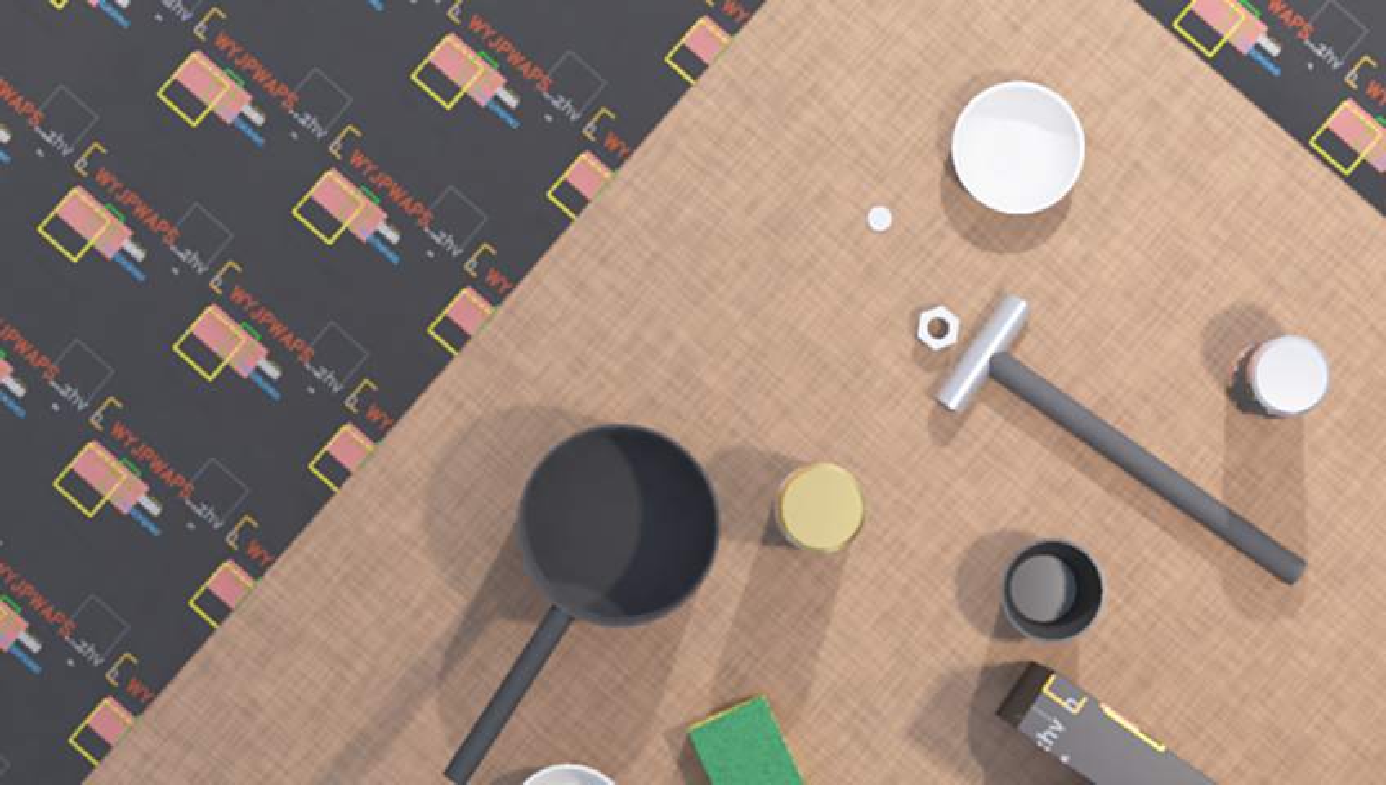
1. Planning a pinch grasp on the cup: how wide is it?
About 9 centimetres across.
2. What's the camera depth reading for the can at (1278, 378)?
I'd say 248 centimetres.
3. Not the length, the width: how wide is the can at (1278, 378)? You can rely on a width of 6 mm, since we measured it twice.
I think there's been a mix-up: it looks like 6 centimetres, not 6 mm.
